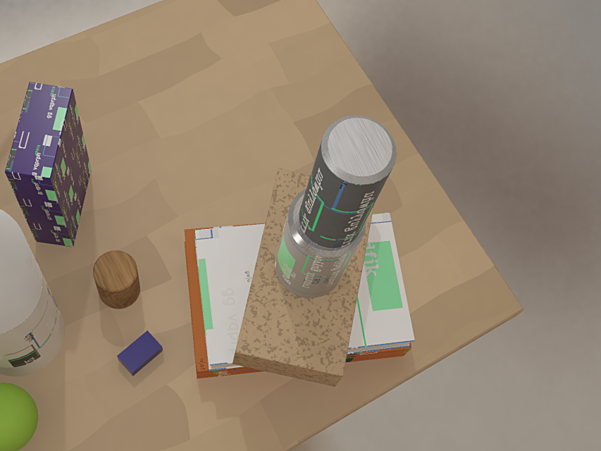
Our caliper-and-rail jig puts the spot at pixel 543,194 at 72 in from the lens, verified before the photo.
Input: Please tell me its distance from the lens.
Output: 72 in
